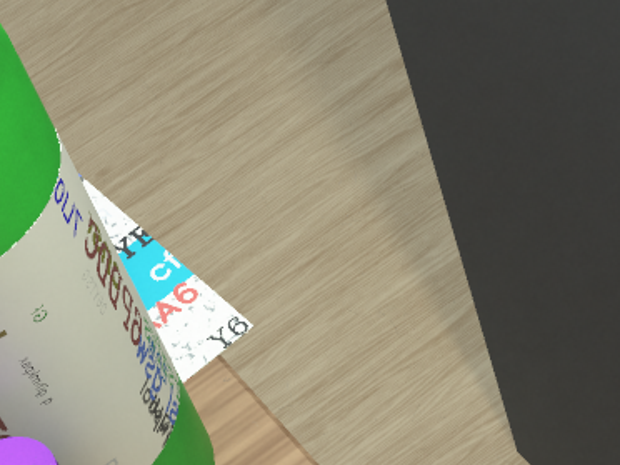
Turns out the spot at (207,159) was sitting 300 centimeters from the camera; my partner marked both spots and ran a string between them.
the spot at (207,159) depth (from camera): 300 centimeters
